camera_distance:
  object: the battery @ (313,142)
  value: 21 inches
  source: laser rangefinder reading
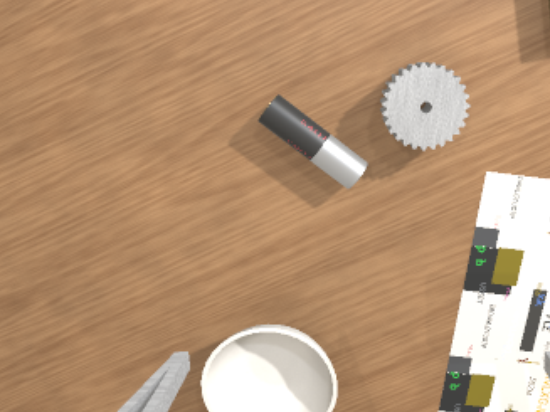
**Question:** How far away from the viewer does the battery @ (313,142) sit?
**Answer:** It's 21 inches, as stated.

